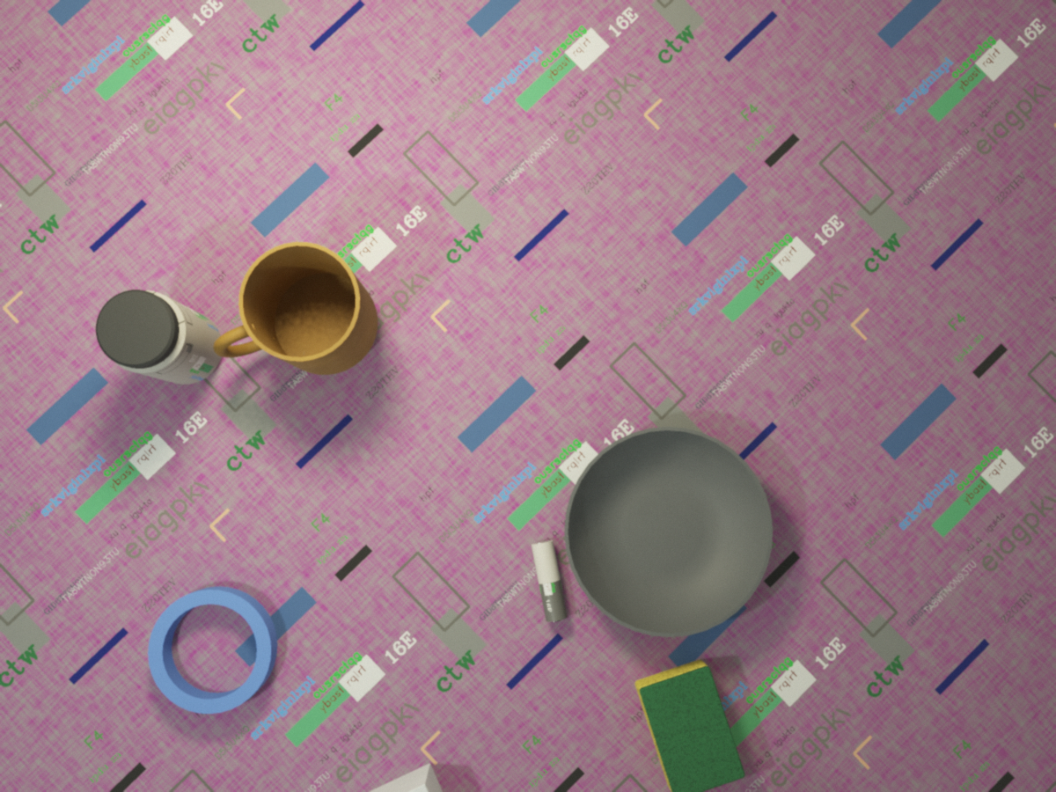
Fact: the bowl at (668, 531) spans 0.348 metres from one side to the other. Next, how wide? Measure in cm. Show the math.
Real size ≈ 34.8 cm (your figure)
Answer: 34.8 cm
